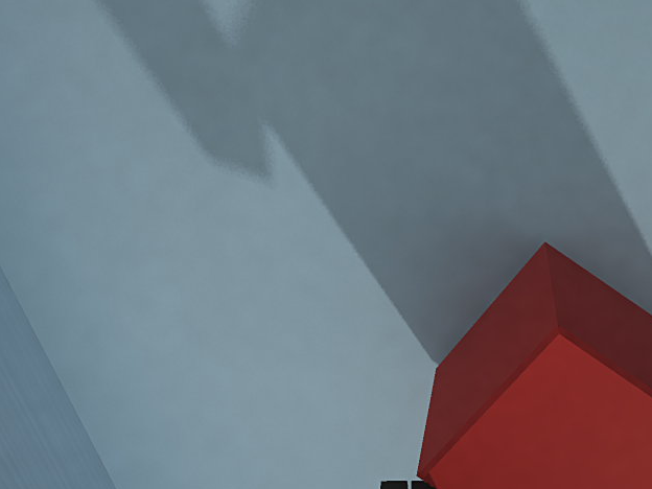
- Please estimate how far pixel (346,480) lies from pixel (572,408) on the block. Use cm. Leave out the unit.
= 7.8
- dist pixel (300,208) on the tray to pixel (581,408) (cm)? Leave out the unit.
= 6.9
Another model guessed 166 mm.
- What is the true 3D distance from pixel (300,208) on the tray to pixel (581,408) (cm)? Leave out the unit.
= 6.9
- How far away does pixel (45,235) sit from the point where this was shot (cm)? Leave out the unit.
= 16.2
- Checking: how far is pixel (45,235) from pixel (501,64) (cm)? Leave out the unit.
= 11.1
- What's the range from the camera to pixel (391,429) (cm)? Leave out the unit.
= 15.7
